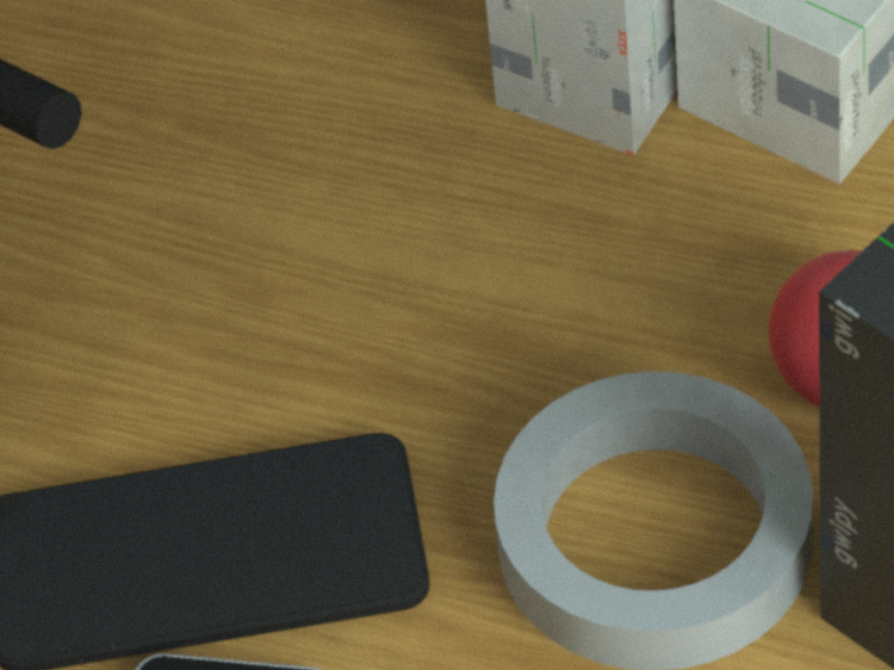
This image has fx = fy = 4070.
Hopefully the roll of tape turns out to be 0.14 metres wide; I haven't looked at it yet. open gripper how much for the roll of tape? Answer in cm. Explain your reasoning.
Distance from the camera ≈ 137.6 cm
Opposite edges: (498, 535), (812, 506)
Apparent span = √((812 - 498)² + (535 - 506)²) = 315 px
Actual span = distance from the camera · apparent span / focal length = 137.6 · 315 / 4070 = 10.6 cm
